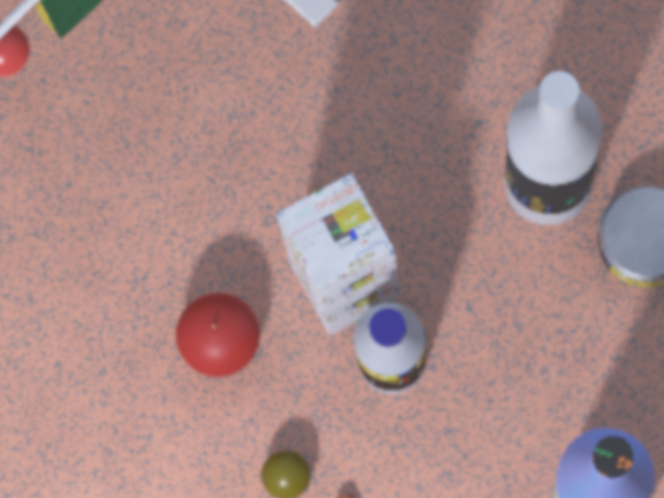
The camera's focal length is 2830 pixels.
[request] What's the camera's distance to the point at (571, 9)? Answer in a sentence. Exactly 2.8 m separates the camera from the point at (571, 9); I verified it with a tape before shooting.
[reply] It's 2.8 m.
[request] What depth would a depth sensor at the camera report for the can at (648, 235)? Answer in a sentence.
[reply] That's 2.71 m.
